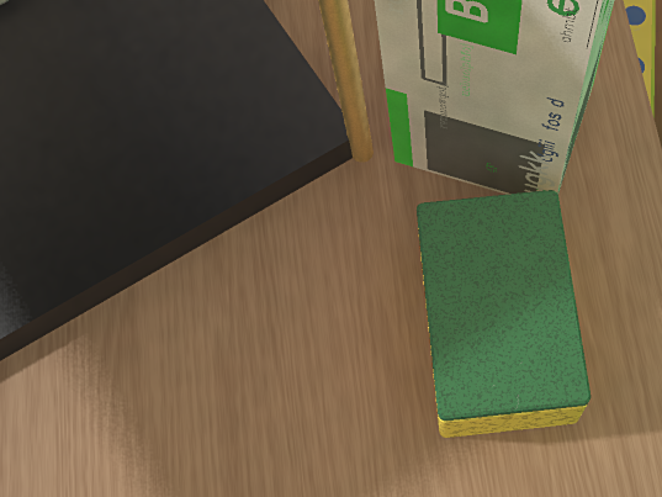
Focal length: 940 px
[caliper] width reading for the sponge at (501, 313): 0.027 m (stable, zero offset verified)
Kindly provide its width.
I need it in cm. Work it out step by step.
Physical size = 2.7 cm (your figure)
There's nothing to calculate: the width is 2.7 cm.
